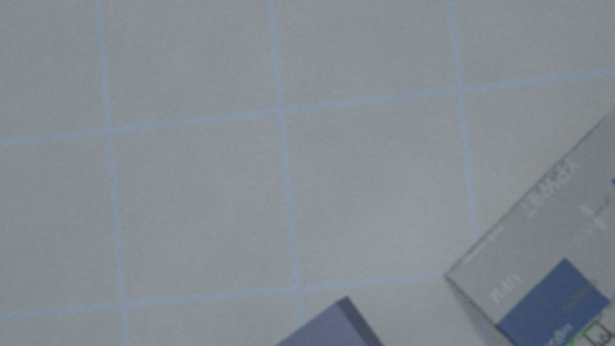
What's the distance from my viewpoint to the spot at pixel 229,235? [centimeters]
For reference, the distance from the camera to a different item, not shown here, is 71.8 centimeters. ~24.6 centimeters
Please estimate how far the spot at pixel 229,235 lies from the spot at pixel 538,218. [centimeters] ~10.1 centimeters
